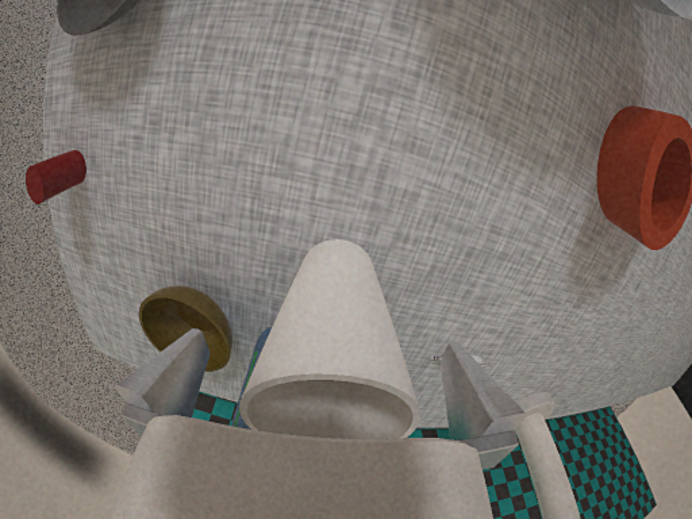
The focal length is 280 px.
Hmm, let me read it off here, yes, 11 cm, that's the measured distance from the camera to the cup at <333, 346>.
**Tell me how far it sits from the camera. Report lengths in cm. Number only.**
11

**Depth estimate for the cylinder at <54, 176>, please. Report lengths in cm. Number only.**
14.3

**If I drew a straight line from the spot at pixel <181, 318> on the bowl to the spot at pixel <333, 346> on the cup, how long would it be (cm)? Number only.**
23.1

